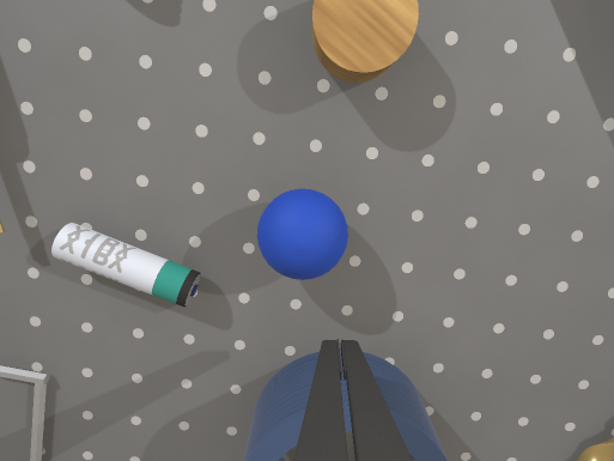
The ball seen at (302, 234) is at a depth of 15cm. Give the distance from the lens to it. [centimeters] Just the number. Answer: 15
